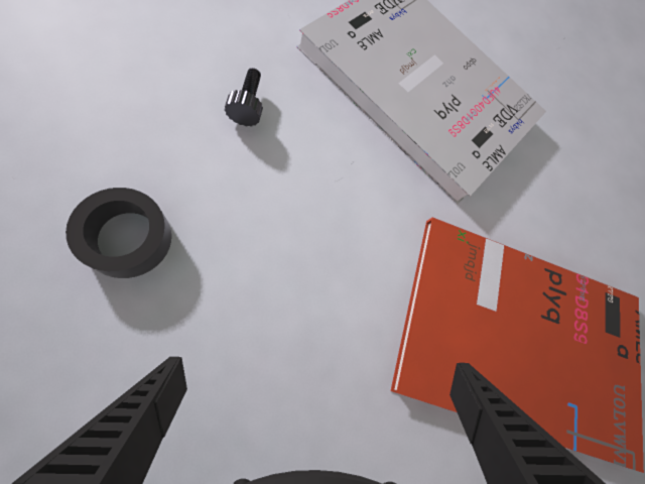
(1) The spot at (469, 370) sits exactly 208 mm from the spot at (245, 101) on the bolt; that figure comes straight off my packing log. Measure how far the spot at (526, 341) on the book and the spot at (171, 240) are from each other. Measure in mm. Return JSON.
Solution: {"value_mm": 254}
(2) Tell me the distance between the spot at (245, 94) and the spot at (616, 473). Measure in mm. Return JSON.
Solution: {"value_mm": 369}
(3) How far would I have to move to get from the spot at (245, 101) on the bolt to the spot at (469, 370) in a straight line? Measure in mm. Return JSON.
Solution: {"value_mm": 208}
